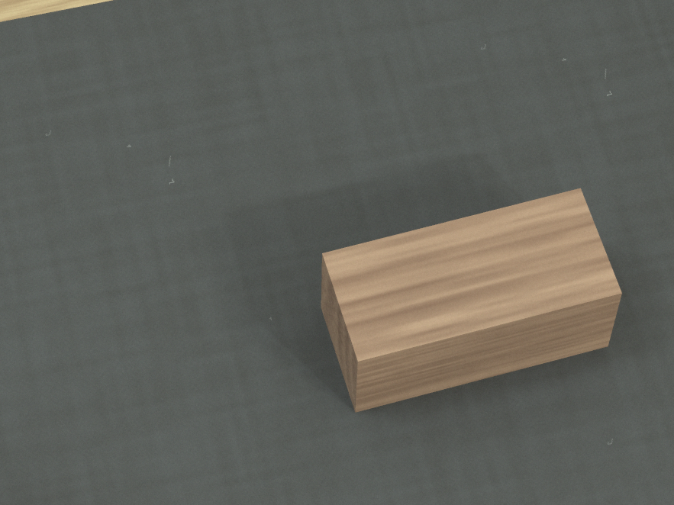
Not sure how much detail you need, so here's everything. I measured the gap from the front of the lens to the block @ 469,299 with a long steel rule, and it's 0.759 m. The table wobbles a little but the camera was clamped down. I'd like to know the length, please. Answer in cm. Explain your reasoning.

Depth = 75.9 cm (from the question)
Opposite edges: (330, 335), (609, 262)
Size in pixels = √((609 − 330)² + (335 − 262)²) = 288 px
Focal length ≈ 2380 px
Actual size = depth × size in pixels ÷ focal length = 75.9 × 288 ÷ 2380 = 9.2 cm
